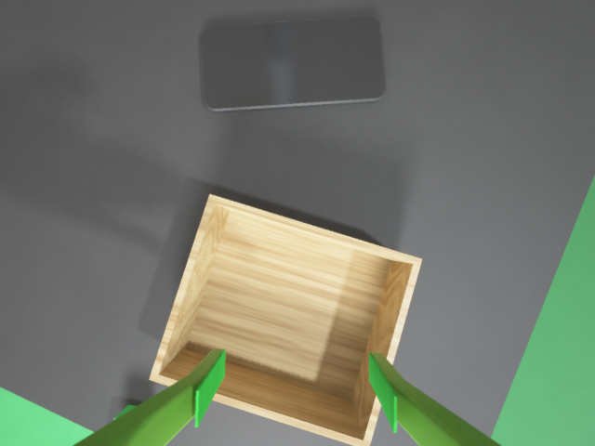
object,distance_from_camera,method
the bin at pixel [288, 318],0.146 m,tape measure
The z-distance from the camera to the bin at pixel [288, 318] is 0.146 m.
